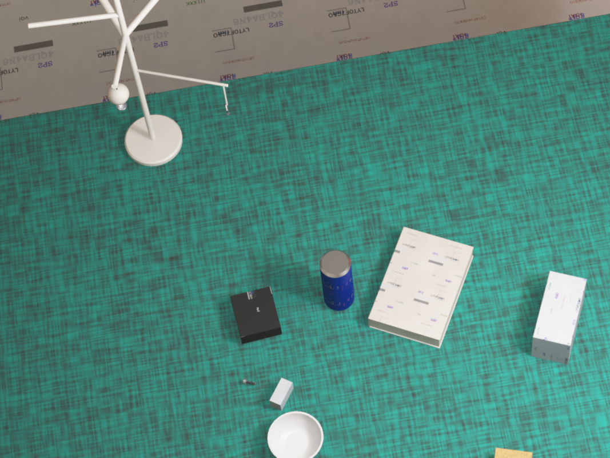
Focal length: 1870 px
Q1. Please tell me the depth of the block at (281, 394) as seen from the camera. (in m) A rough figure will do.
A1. 3.1 meters

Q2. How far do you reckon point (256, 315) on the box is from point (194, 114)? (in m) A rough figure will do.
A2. 0.4 meters

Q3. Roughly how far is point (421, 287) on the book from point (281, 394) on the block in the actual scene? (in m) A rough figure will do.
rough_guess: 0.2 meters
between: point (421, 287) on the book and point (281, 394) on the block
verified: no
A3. 0.3 meters

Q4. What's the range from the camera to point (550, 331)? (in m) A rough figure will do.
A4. 3.1 meters

